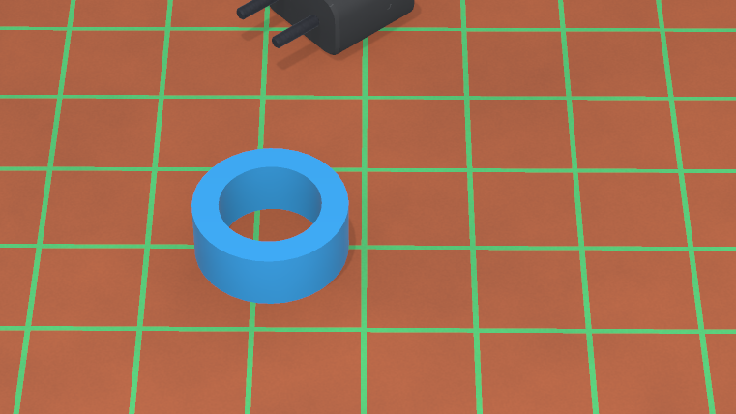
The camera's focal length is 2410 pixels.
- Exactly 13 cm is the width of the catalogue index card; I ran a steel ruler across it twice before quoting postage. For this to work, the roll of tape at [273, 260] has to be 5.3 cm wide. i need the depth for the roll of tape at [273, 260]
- roughly 72.7 cm
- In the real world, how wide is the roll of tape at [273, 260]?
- roughly 4.7 cm
